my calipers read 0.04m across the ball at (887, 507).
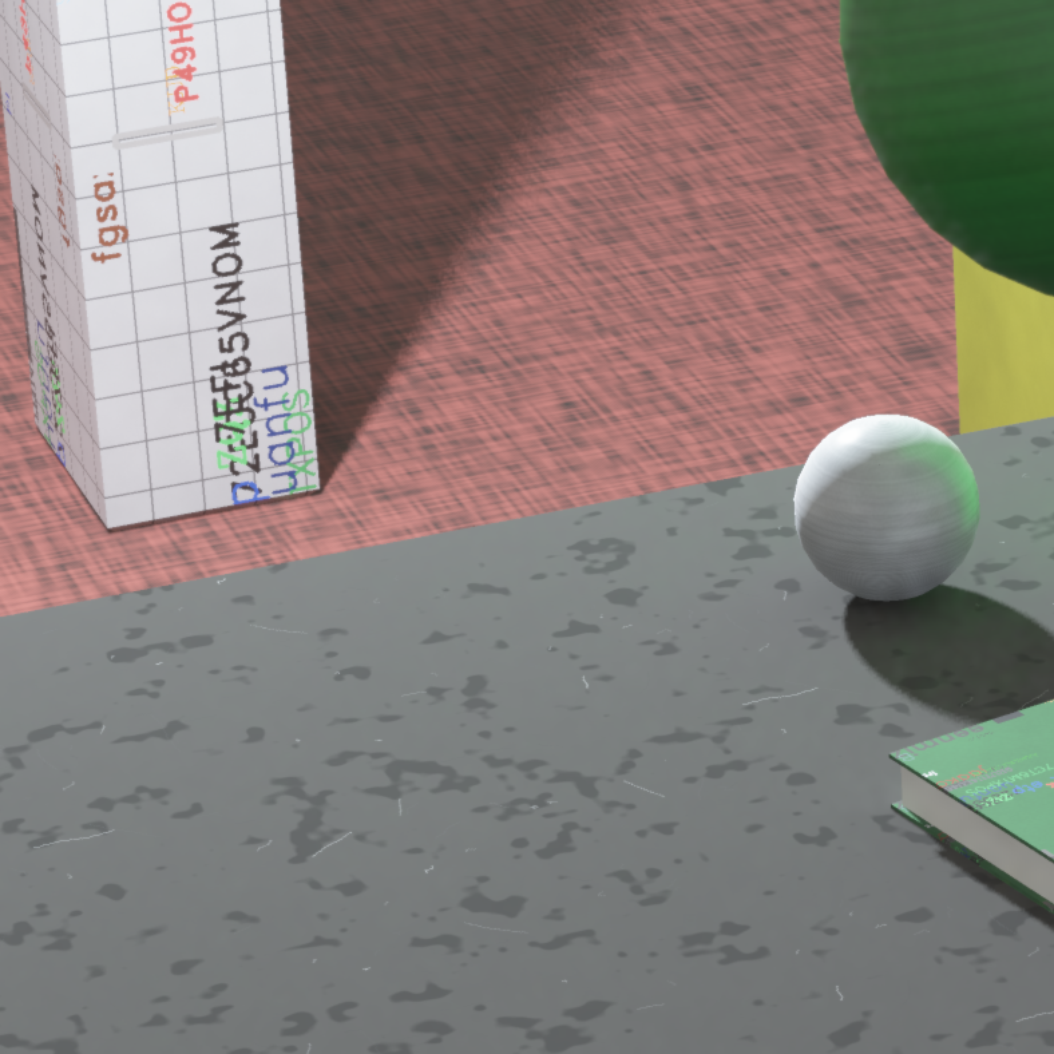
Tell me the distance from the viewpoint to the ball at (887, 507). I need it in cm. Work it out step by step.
Actual size = 4.0 cm, as given
Edges: (795, 507), (978, 507)
Apparent size = 978 - 795 = 183 px
Focal length ≈ 6600 px
Distance = focal length · actual size / apparent size = 6600 · 4.0 / 183 = 144.3 cm
